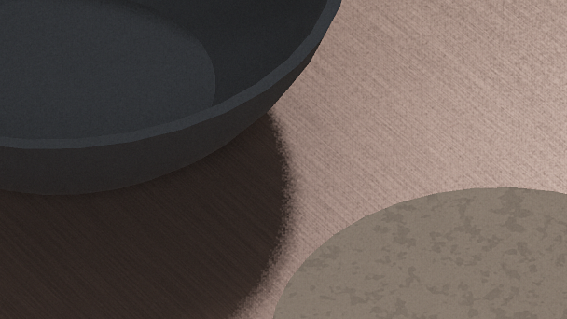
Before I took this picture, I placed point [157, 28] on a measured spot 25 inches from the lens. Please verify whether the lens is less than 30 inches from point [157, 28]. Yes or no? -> yes
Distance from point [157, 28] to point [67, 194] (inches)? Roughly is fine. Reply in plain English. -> Between point [67, 194] and point [157, 28], the distance is 2 inches.
